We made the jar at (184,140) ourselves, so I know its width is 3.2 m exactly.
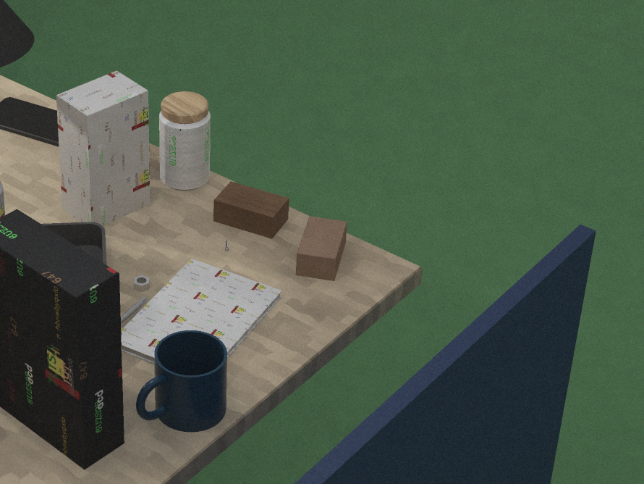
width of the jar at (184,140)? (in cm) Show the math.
3.2 m can't be right, so I'll go by the picture.
Depth: about 213.8 cm
Edges: (159, 140), (209, 140)
Size in the image = 209 - 159 = 50 px
Focal length: about 1610 px
Physical size = depth * size in the image / focal length = 213.8 * 50 / 1610 = 6.6 cm
